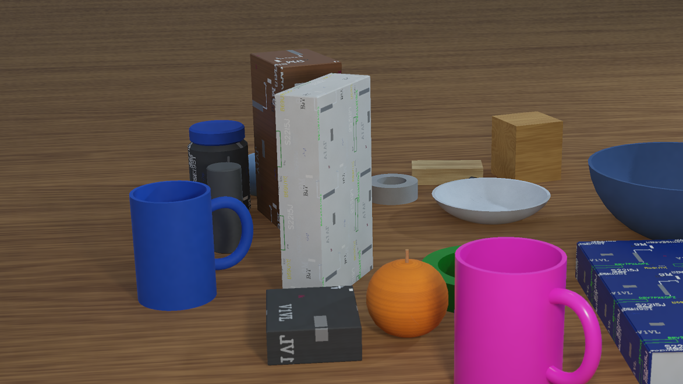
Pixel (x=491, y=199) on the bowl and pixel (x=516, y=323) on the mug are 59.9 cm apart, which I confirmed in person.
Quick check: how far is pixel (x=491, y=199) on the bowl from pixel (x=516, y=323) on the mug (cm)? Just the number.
59.9
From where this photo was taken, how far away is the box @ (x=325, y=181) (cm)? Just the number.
109.5
